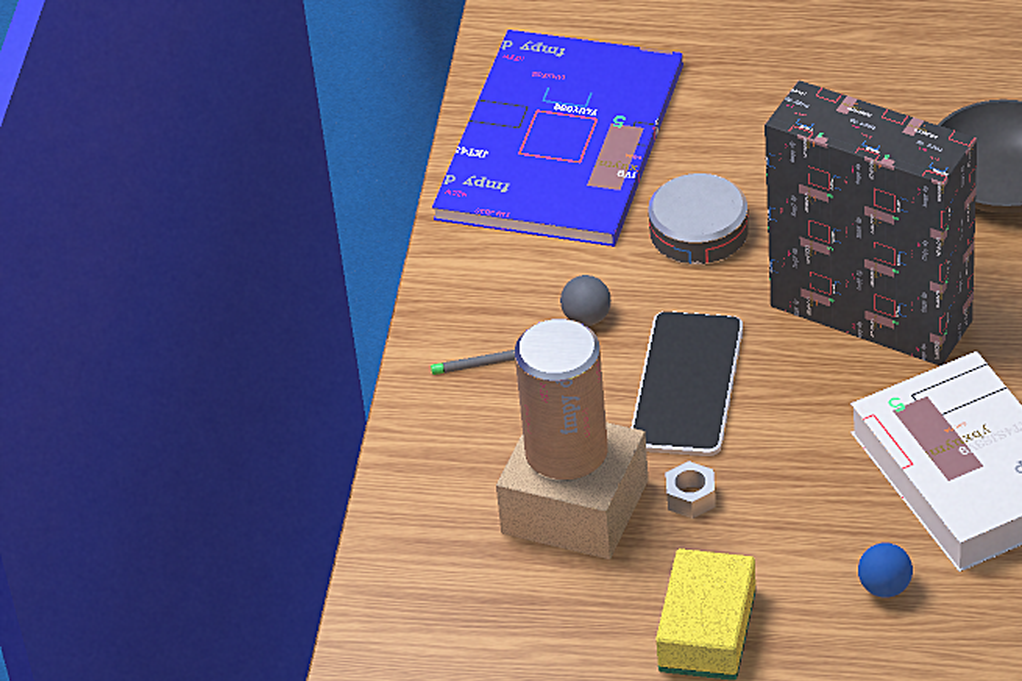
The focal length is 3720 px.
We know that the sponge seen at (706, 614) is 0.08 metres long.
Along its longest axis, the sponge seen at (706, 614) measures 0.08 metres.
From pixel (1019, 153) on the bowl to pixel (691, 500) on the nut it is 0.4 metres.
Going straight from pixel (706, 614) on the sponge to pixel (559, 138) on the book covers 0.46 metres.
